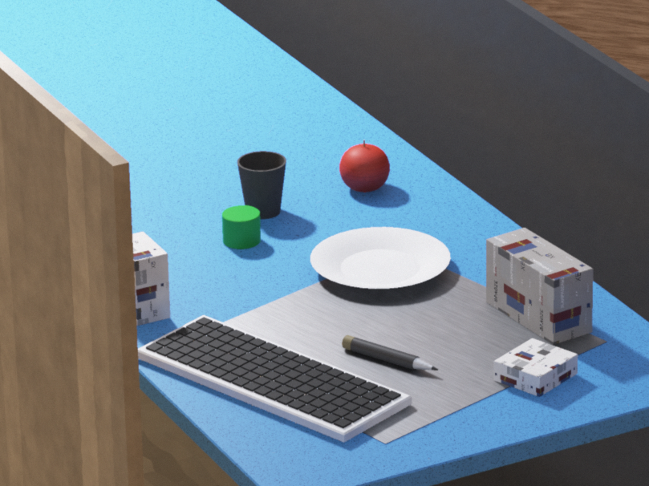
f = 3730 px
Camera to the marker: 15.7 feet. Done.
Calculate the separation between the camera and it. 15.7 feet
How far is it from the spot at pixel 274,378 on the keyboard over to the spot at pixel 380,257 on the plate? 1.3 feet
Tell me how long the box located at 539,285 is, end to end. 0.6 feet
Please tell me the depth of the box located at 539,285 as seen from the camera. 15.8 feet
